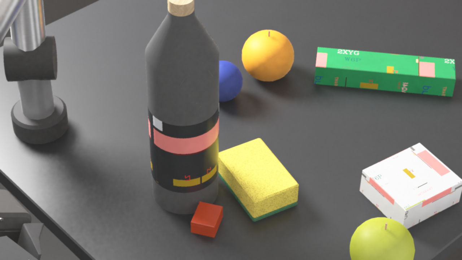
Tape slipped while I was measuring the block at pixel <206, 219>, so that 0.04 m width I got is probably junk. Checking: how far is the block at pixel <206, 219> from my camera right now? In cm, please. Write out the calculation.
Actual size ≈ 3.5 cm
Endpoints: (193, 216), (220, 222)
Size in the image = √((220 - 193)² + (222 - 216)²) = 28 px
Focal length ≈ 1020 px
Distance from the camera = focal length · actual size / size in the image = 1020 · 3.5 / 28 = 127.5 cm
